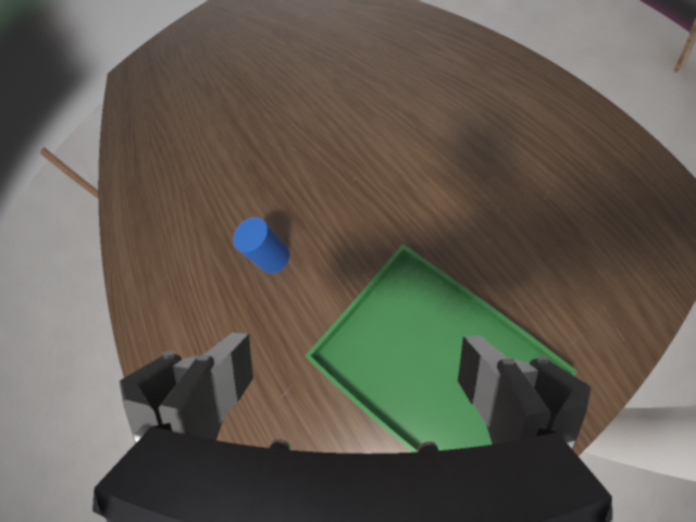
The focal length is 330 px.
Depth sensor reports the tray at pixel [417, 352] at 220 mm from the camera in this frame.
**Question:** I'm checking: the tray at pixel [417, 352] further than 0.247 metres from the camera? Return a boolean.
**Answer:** False

